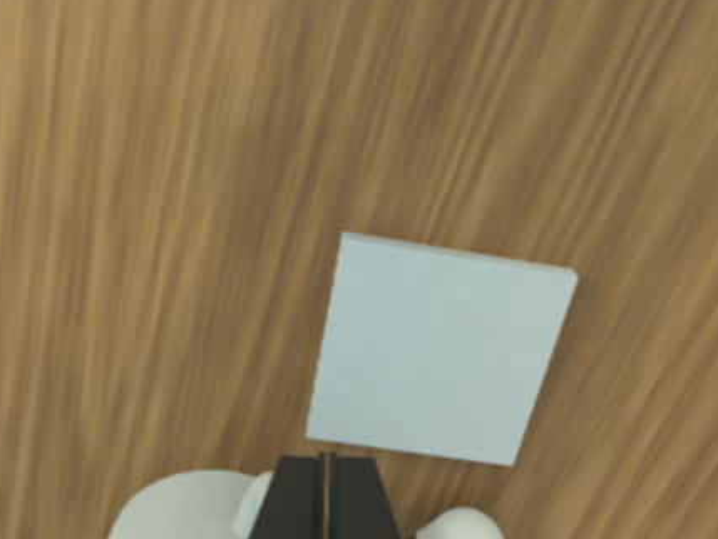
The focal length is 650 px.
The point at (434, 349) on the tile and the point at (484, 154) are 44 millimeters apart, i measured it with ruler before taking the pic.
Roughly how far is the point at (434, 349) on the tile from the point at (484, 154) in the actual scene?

44 millimeters

